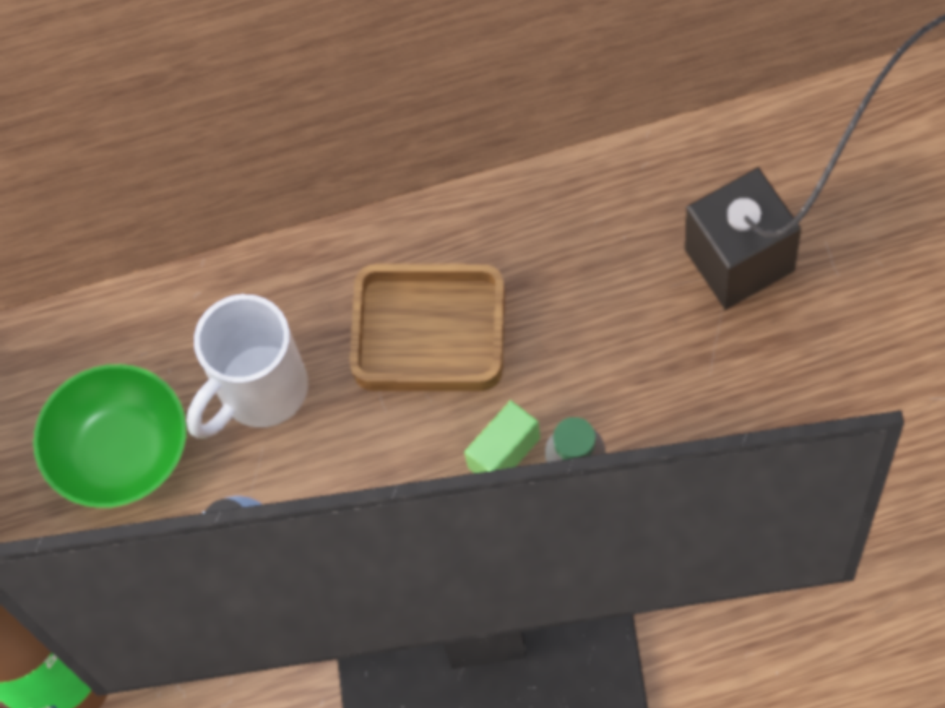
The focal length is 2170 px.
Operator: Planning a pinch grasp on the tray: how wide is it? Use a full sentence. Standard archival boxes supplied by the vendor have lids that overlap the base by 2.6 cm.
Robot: In reality, the tray is 12 cm wide.
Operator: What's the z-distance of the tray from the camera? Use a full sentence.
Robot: Relative to the camera, the tray sits at a depth of 169 cm.
